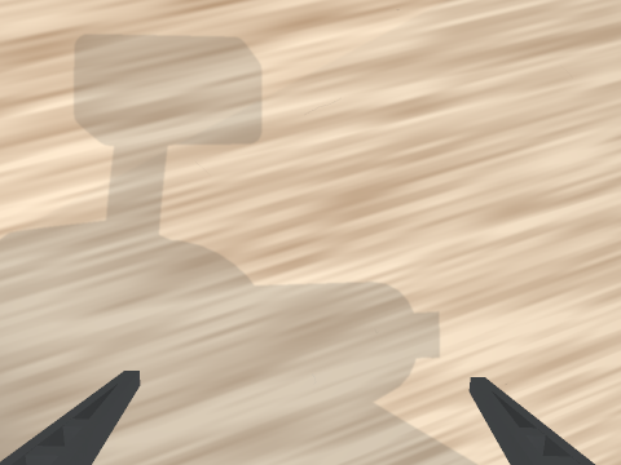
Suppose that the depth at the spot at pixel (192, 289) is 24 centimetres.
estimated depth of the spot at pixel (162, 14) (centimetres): 24
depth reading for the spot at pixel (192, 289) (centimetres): 24
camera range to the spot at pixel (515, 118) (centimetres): 28
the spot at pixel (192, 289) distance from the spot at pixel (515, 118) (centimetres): 21
